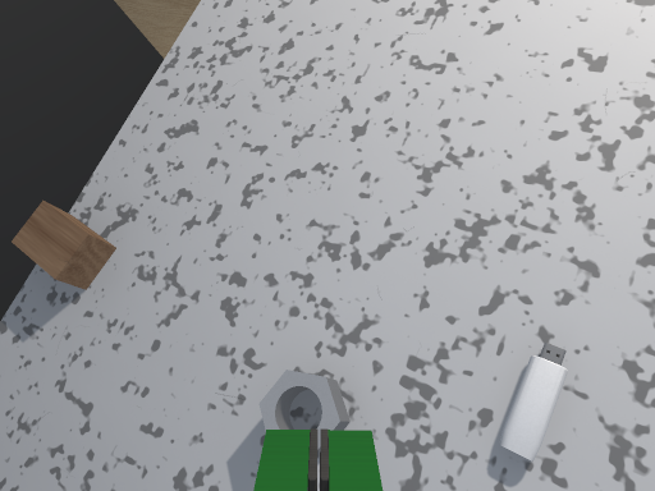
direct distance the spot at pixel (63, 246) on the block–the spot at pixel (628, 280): 0.279 metres
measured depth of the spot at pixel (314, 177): 0.256 metres
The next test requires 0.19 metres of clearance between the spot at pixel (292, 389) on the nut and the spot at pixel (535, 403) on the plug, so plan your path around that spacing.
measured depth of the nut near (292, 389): 0.205 metres
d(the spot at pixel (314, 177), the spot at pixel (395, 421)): 0.13 metres
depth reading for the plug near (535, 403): 0.181 metres
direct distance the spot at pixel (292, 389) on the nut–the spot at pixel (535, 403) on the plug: 0.098 metres
